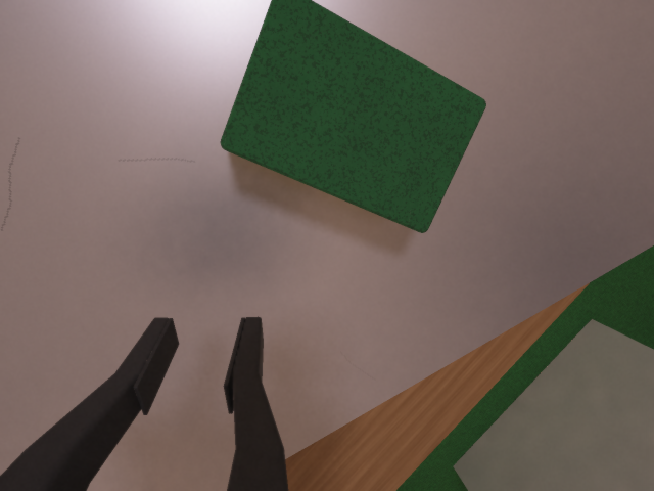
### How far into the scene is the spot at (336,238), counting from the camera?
19 cm

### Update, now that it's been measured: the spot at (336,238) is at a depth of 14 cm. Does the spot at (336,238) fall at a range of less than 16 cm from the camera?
Yep

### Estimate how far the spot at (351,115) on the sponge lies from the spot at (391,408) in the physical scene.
13 cm

